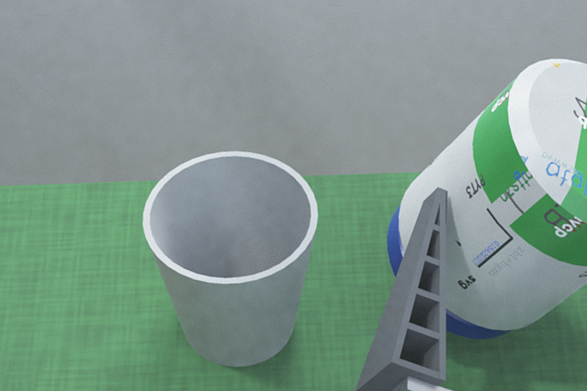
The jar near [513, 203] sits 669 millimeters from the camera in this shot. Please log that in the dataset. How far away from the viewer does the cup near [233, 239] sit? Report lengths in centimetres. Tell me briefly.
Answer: 80.5 cm.
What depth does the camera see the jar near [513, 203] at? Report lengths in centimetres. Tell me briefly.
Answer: 66.9 cm from the camera.
